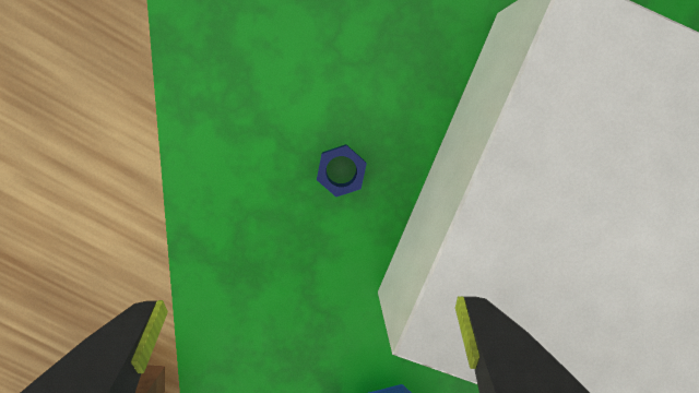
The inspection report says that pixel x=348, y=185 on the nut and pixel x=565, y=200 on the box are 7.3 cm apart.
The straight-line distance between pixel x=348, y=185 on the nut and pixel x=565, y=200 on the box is 7.3 cm.
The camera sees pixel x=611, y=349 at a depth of 13.2 cm.
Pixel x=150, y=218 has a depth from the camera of 17.2 cm.
